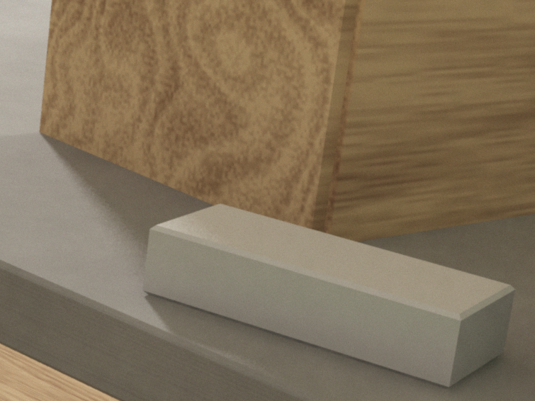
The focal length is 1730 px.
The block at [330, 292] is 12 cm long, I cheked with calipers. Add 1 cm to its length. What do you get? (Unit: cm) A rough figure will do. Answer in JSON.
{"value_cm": 13}
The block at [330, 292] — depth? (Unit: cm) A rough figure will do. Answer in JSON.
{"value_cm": 54}
